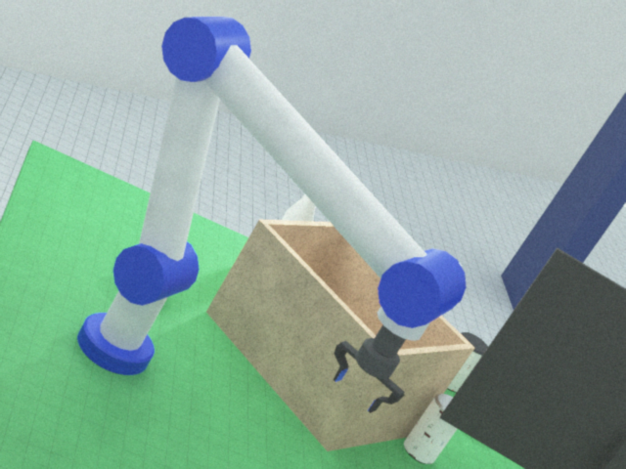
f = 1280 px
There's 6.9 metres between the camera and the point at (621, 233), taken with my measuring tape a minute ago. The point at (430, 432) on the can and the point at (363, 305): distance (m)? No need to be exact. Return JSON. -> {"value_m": 0.3}
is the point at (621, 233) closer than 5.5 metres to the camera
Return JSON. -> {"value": false}
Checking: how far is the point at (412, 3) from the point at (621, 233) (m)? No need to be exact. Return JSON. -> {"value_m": 2}
